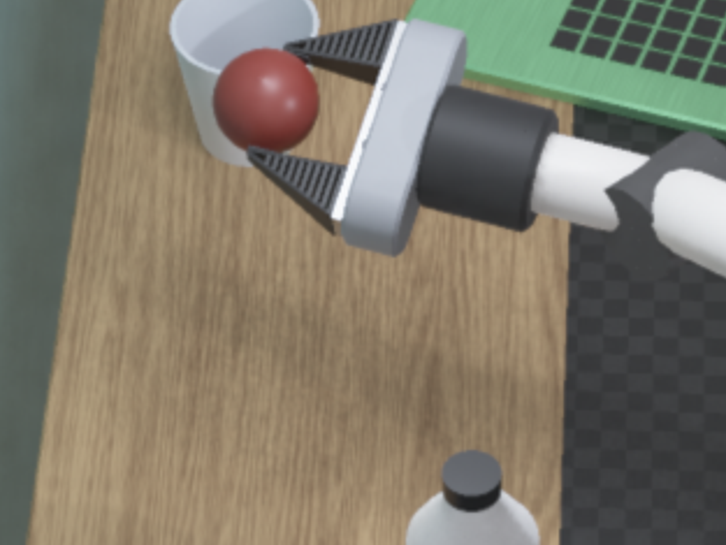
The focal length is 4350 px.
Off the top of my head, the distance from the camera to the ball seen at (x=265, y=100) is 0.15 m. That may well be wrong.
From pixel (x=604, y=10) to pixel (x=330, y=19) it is 0.17 m.
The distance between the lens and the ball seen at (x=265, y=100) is 2.25 m.
